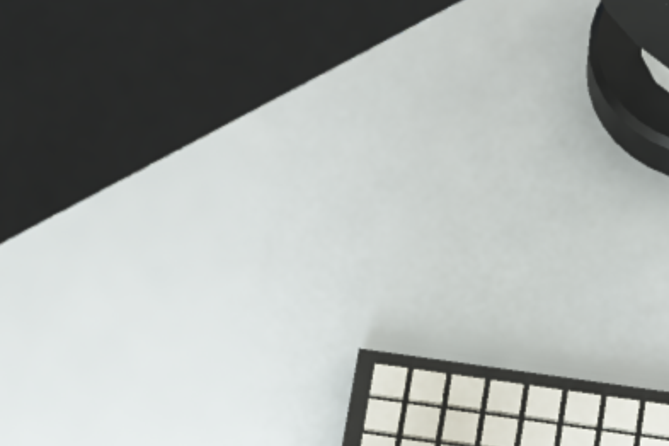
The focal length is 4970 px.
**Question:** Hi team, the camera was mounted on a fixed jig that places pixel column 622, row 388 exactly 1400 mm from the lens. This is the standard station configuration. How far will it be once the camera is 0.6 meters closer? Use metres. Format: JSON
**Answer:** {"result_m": 0.8}

